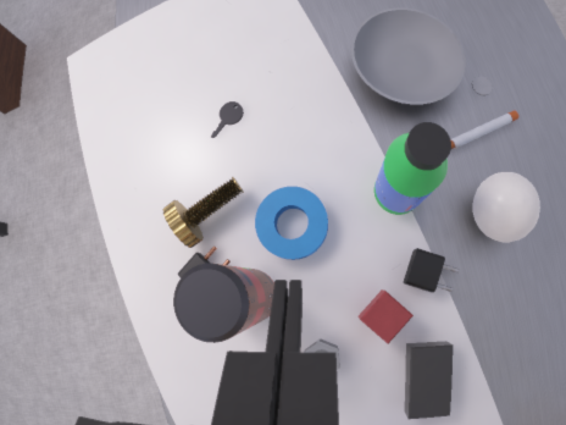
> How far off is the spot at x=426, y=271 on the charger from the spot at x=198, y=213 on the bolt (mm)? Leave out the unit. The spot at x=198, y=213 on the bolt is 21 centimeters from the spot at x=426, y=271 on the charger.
210
